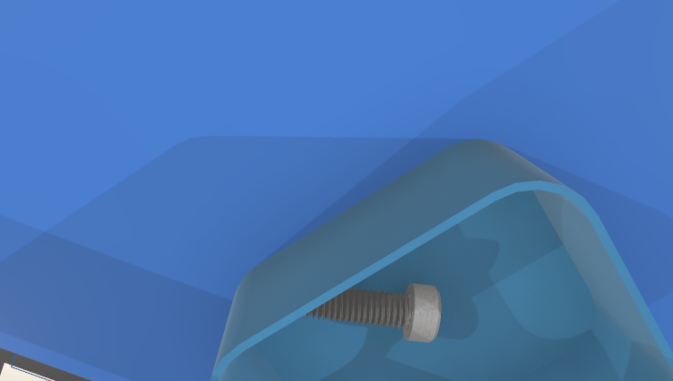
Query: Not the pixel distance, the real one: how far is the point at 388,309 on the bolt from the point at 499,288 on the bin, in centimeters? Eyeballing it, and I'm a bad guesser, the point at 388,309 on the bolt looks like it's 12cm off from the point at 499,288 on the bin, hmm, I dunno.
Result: ~5.6cm
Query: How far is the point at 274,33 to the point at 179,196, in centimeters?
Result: ~8.2cm
